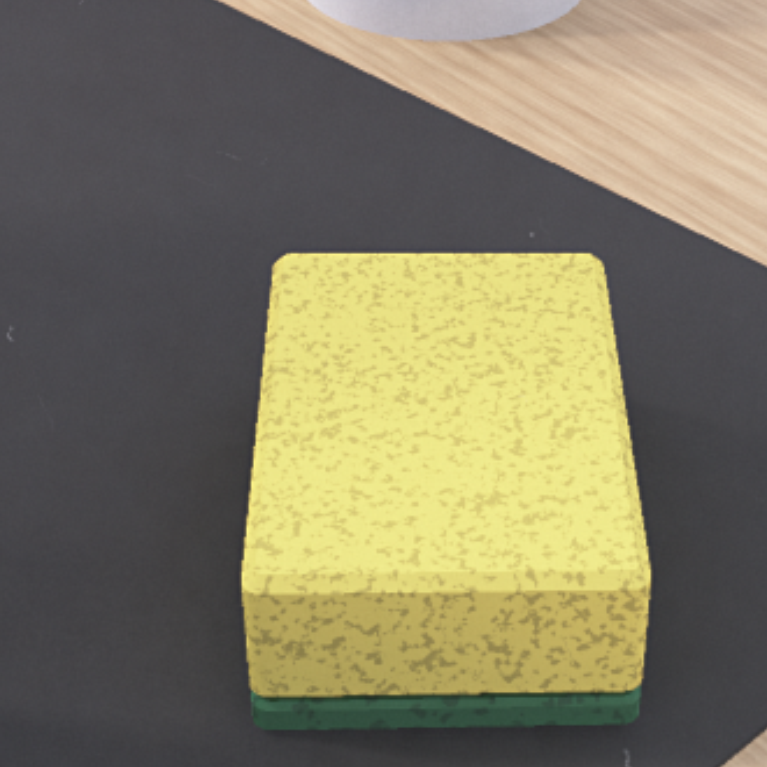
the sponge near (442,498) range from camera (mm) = 285
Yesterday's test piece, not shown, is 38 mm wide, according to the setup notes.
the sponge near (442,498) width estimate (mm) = 57
